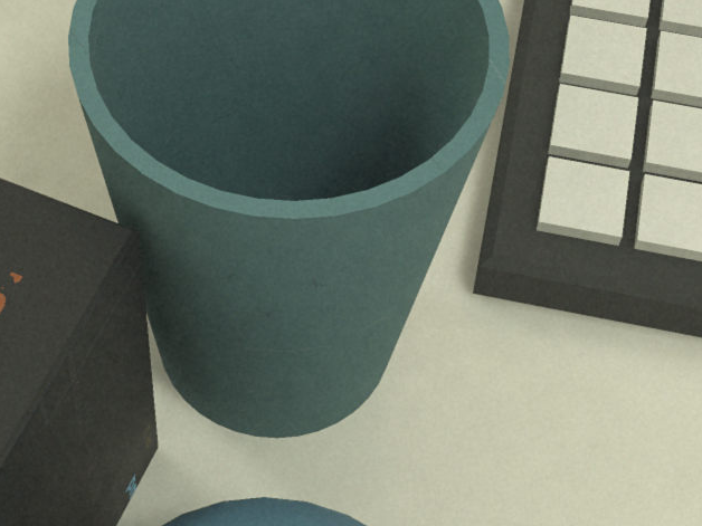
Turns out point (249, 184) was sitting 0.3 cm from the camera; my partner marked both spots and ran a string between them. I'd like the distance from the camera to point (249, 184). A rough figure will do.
0.3 cm can't be right. It looks like about 0.3 m.
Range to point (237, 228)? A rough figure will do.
0.22 m
